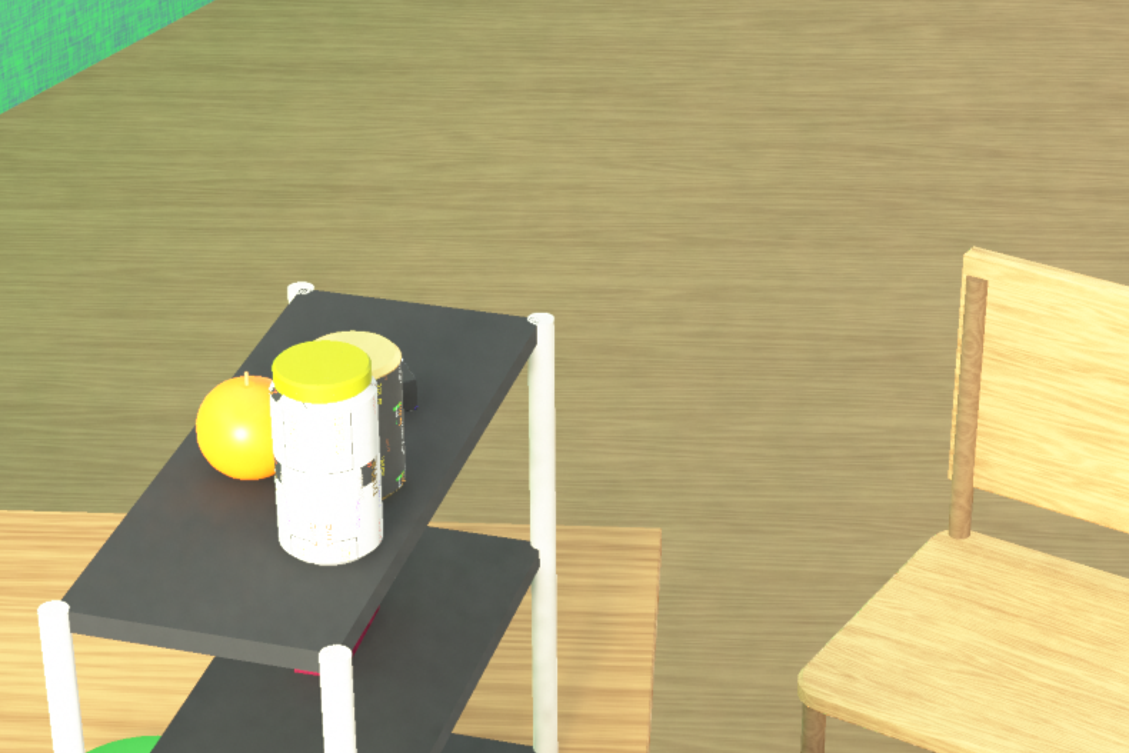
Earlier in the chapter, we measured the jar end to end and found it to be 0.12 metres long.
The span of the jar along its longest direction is 0.12 metres.
